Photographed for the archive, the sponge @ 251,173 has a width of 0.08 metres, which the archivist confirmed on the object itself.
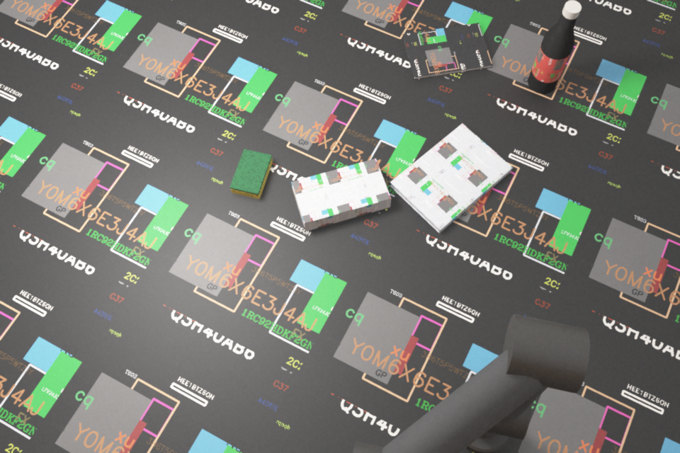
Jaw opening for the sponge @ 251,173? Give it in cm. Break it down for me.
True size ≈ 8.0 cm, as given
There's nothing to calculate: the width is 8.0 cm.
